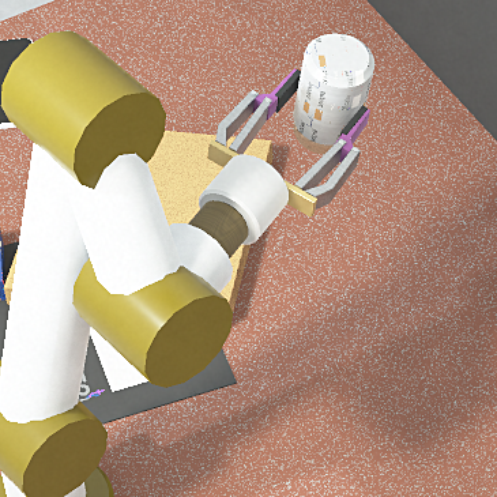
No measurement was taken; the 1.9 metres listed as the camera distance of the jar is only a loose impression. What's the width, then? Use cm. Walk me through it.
Distance from the camera ≈ 203.2 cm
Endpoints: (299, 87), (365, 100)
Size in pixels = √((365 - 299)² + (100 - 87)²) = 67 px
Focal length ≈ 2220 px
Actual size = distance from the camera · size in pixels / focal length = 203.2 · 67 / 2220 = 6.1 cm
